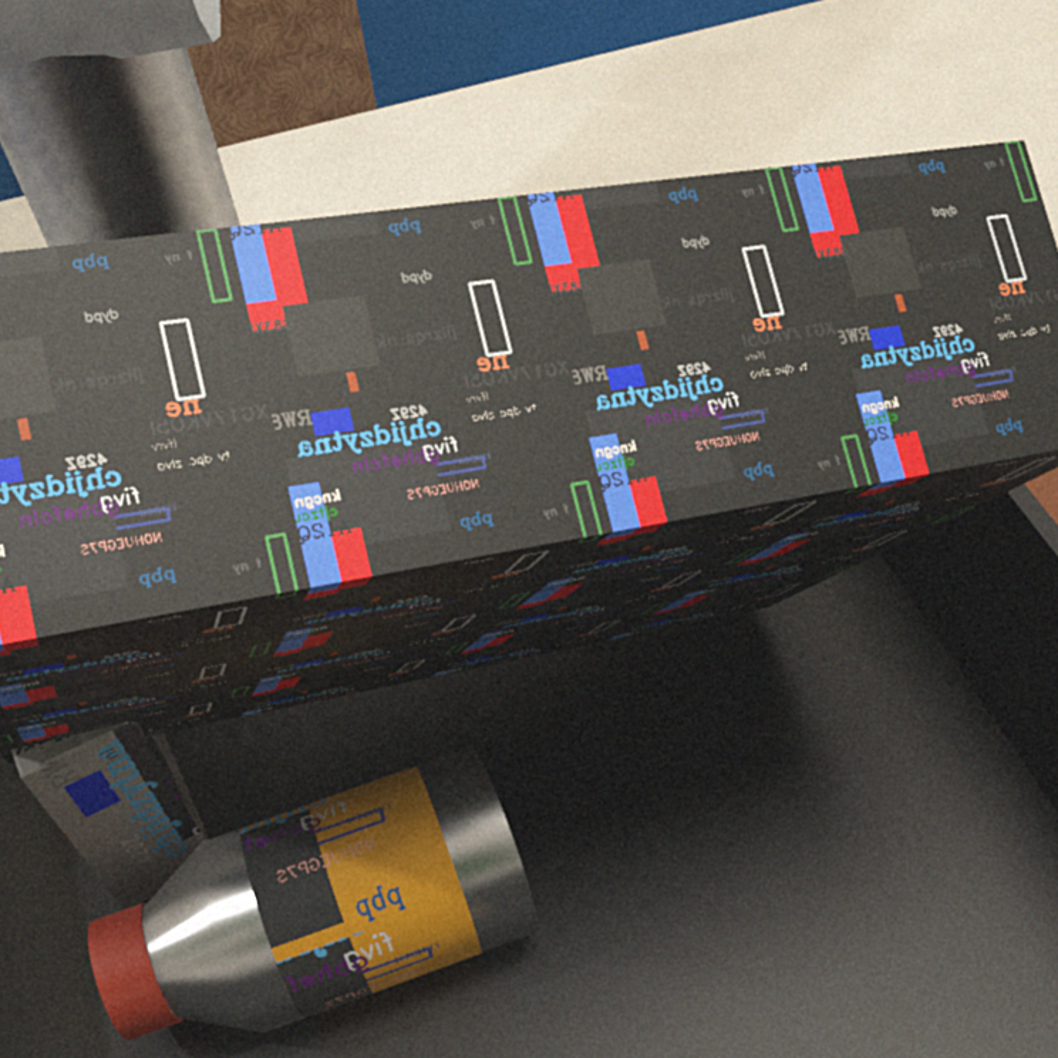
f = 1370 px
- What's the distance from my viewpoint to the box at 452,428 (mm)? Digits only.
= 224
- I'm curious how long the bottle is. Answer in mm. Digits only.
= 102
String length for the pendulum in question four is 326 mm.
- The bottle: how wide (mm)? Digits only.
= 46
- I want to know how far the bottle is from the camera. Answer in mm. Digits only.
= 312
